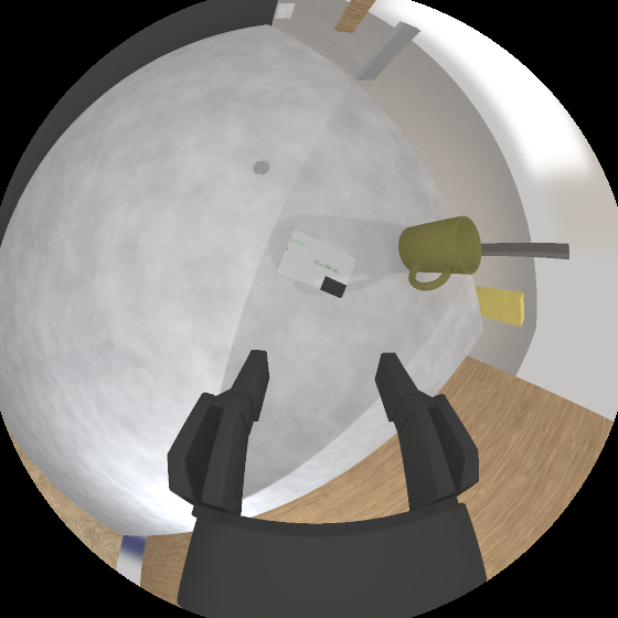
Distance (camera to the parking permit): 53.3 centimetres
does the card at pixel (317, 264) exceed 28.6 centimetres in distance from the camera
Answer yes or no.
No
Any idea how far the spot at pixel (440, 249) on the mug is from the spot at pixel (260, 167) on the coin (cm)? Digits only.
23
